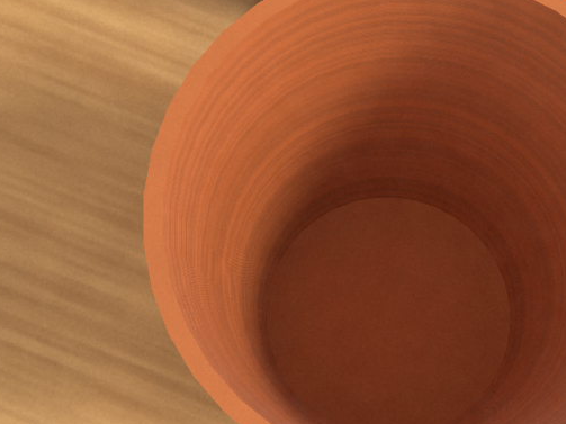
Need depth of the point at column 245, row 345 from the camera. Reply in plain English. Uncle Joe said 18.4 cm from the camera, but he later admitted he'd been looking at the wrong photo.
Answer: The camera is 23.8 cm from the point at column 245, row 345.
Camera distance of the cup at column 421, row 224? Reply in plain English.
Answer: The camera is 27.9 cm from the cup at column 421, row 224.
